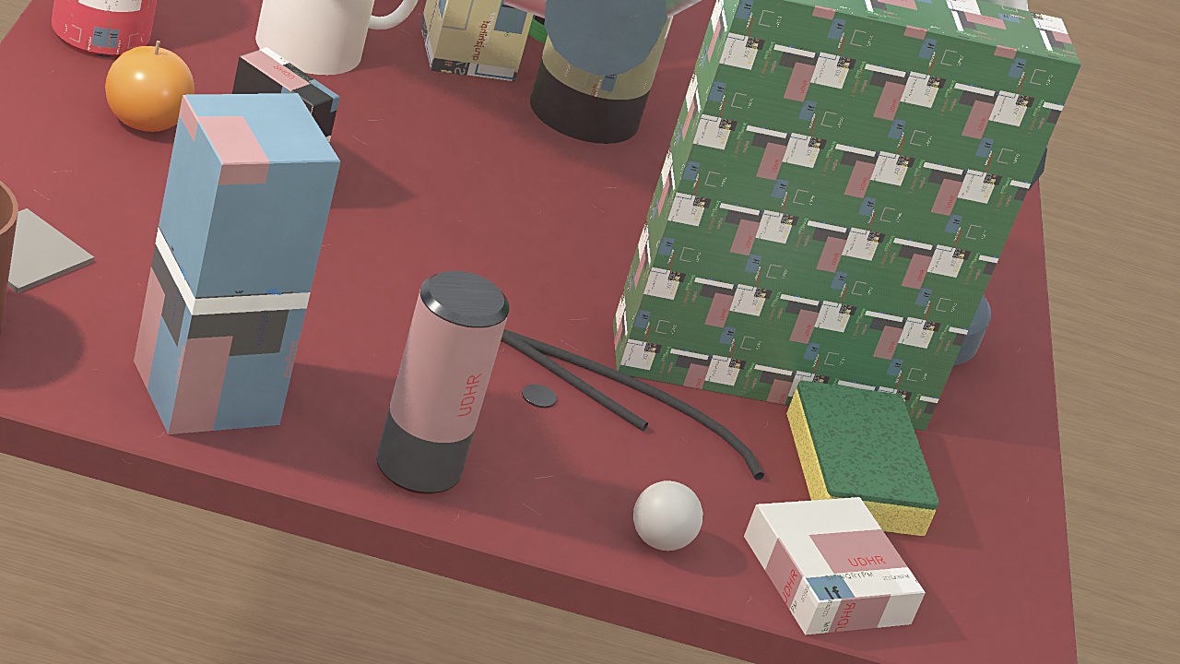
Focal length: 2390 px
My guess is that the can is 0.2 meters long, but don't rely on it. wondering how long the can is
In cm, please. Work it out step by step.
Distance from the camera ≈ 141.5 cm
Edge pixels: (409, 491), (472, 273)
Size in the image = √((472 - 409)² + (491 - 273)²) = 227 px
True size = distance from the camera · size in the image / focal length = 141.5 · 227 / 2390 = 13.4 cm
